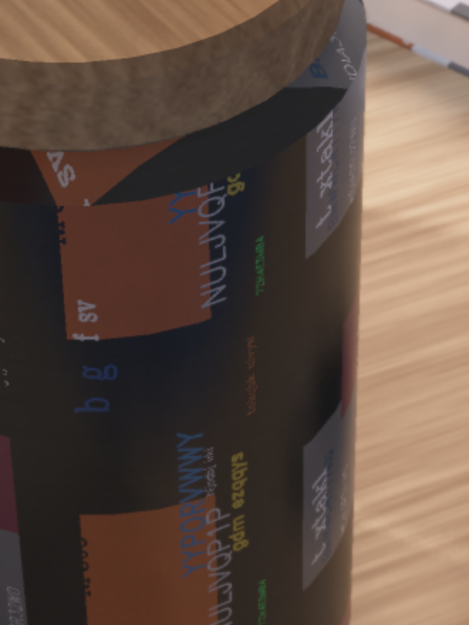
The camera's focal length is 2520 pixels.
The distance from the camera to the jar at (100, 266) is 13.5 inches.
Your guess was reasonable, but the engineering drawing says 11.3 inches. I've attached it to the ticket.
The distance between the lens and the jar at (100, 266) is 11.3 inches.
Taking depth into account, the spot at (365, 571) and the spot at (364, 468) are 0.9 inches apart.
